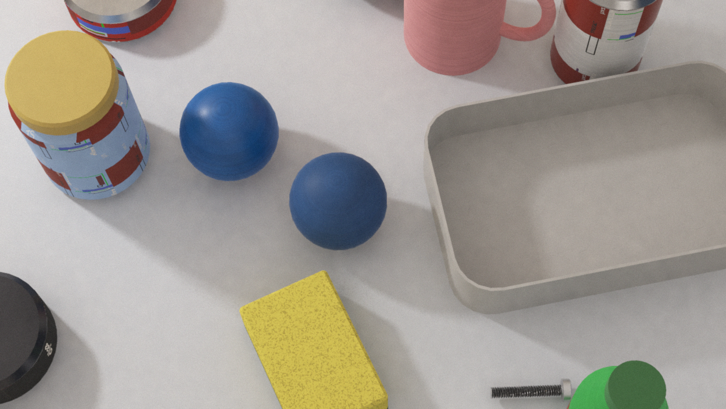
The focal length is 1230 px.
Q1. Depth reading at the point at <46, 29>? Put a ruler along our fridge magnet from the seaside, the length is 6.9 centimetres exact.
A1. around 93.7 centimetres

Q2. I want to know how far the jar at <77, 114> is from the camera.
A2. around 77.8 centimetres

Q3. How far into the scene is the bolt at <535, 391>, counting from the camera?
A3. around 80.5 centimetres

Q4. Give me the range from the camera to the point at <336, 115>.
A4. around 90.1 centimetres

